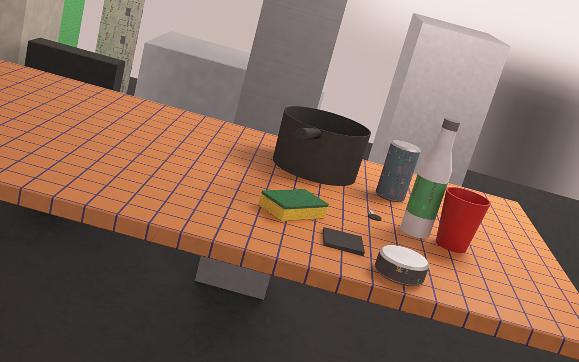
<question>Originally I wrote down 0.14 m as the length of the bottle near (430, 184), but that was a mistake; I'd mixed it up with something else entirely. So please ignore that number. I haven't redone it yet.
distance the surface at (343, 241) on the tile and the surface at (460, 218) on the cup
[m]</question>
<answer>0.24 m</answer>
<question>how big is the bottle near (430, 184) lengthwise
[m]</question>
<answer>0.24 m</answer>
